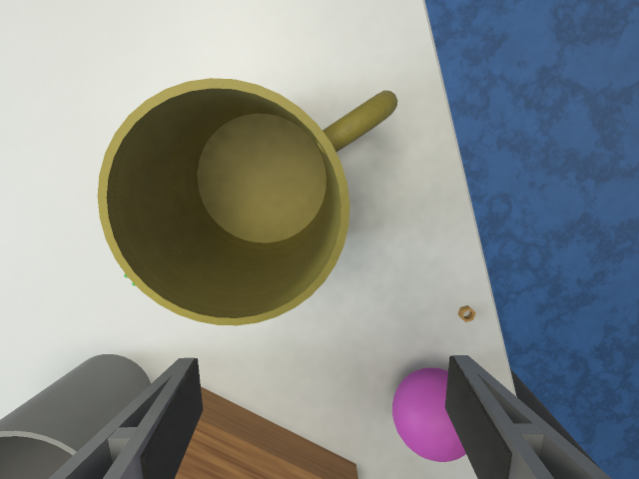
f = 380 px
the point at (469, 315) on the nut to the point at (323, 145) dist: 193 millimeters
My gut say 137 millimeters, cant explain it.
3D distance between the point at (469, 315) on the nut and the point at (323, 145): 193 millimeters
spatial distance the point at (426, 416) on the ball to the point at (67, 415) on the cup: 199 millimeters
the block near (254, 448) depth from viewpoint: 255 millimeters
